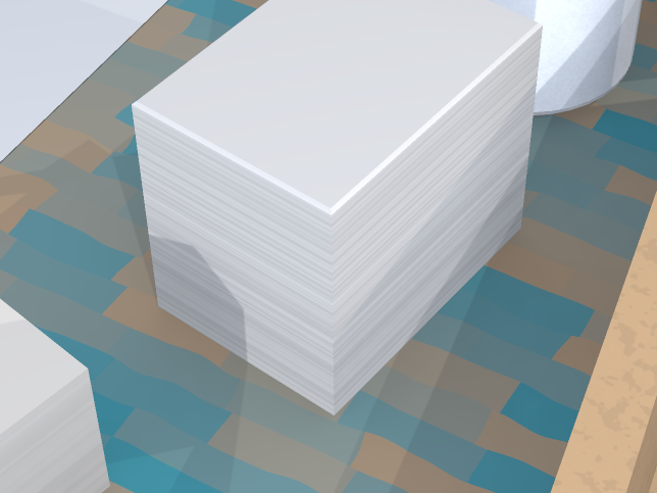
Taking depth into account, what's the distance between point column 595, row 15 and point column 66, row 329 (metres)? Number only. 0.132
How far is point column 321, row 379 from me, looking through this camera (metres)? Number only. 0.307
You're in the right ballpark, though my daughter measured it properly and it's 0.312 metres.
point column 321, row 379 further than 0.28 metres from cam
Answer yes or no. Yes.
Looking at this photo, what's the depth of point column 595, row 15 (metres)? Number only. 0.356
